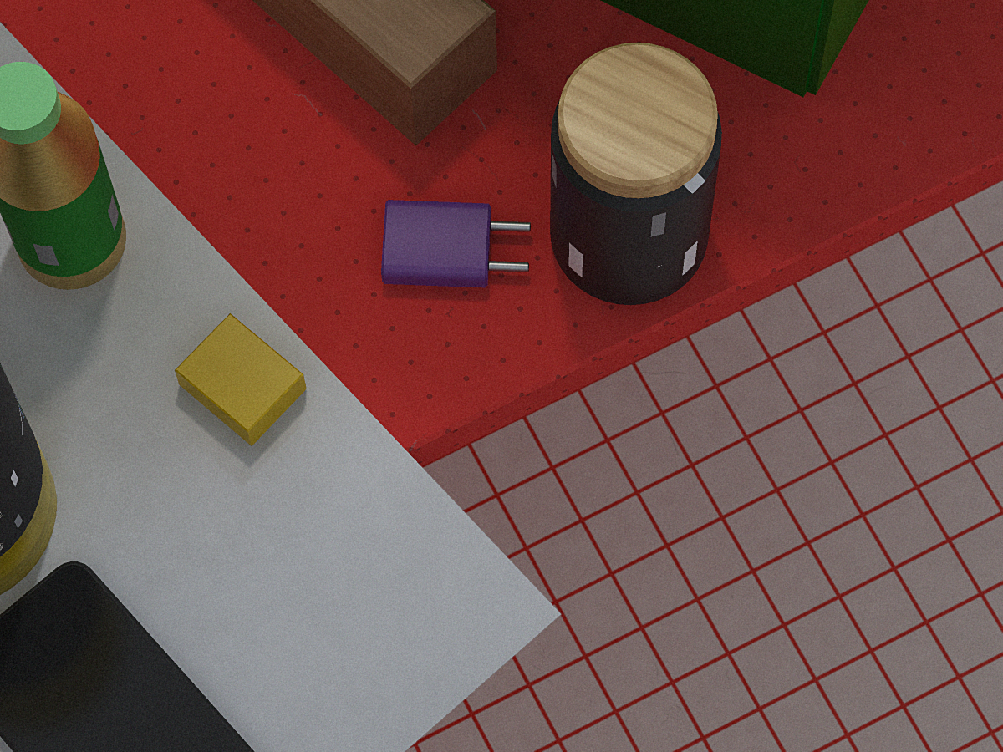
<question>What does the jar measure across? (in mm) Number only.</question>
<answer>67</answer>
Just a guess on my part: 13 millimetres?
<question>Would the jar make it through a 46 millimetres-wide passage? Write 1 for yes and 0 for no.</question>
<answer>0</answer>
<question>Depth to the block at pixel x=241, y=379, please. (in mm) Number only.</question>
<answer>1274</answer>
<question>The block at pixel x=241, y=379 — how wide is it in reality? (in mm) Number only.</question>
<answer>46</answer>
